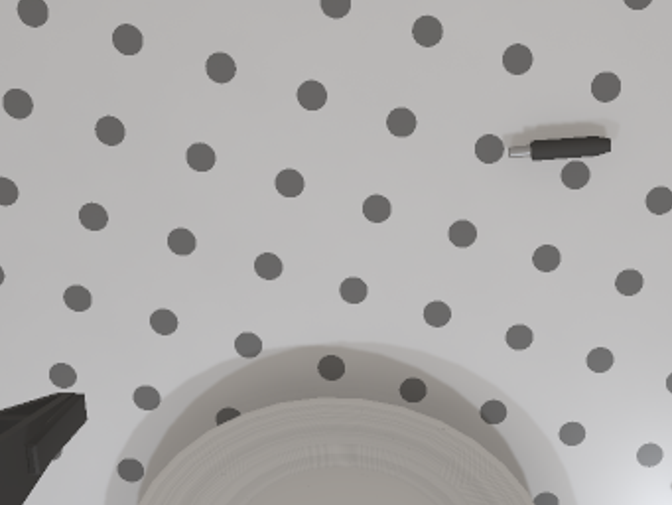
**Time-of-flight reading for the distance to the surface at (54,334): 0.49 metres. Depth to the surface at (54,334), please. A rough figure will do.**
0.49 metres.

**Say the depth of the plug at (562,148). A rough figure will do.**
0.42 metres.

